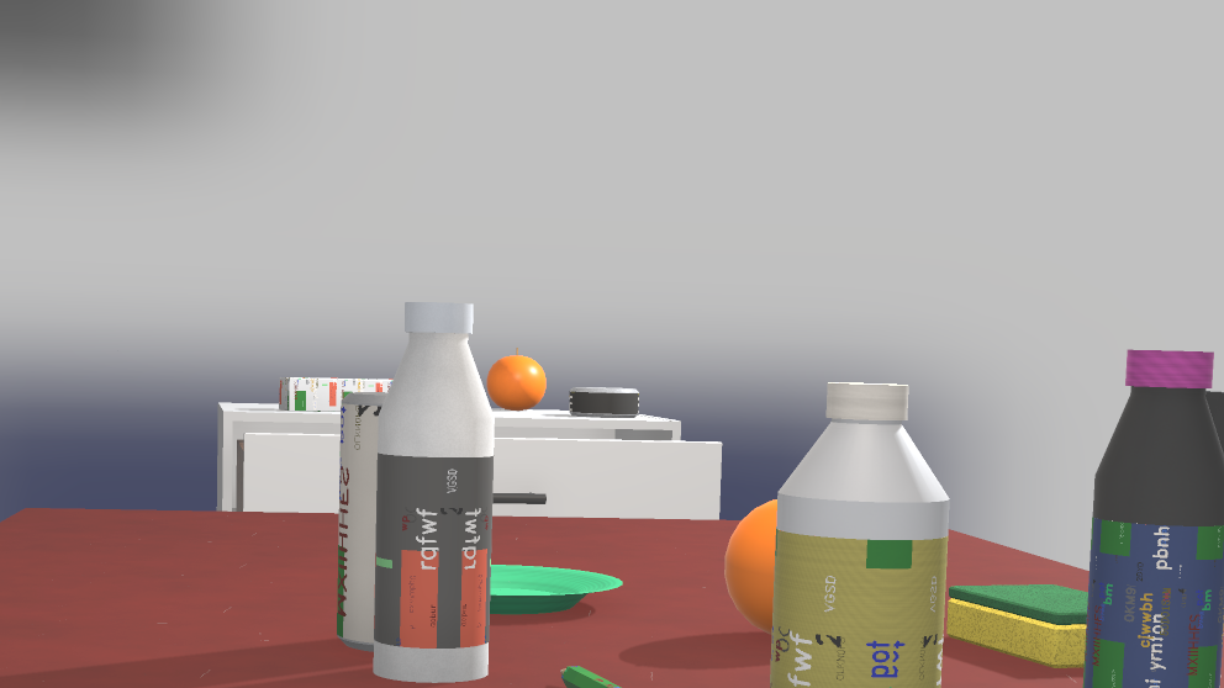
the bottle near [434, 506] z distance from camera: 80 cm
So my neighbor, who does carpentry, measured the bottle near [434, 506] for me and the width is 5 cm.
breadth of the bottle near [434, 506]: 5 cm
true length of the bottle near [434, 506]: 16 cm
